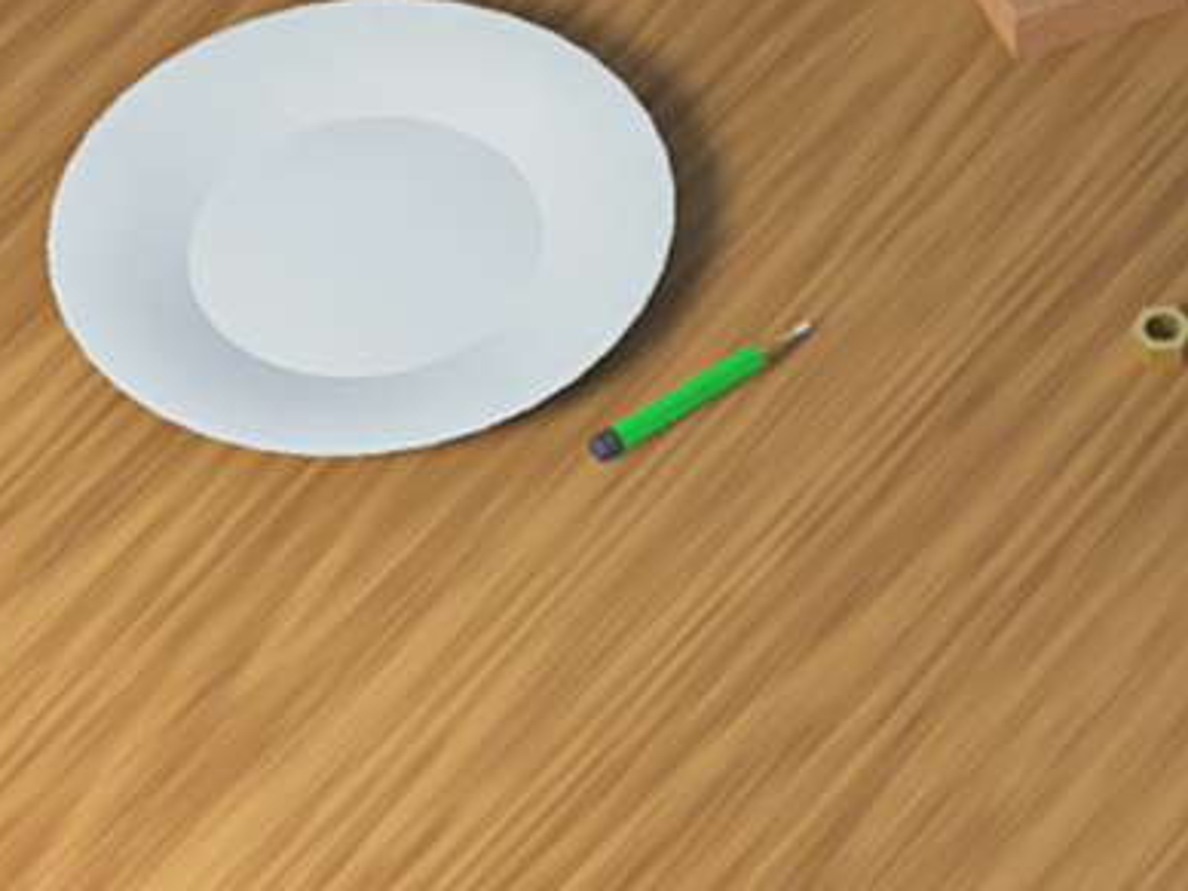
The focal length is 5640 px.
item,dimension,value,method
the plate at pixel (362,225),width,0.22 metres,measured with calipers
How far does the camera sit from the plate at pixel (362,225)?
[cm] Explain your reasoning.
Physical size ≈ 22.0 cm, as given
Opposite edges: (49, 243), (672, 208)
Apparent size = √((672 - 49)² + (243 - 208)²) = 624 px
Depth = focal length × physical size / apparent size = 5640 × 22.0 / 624 = 198.8 cm
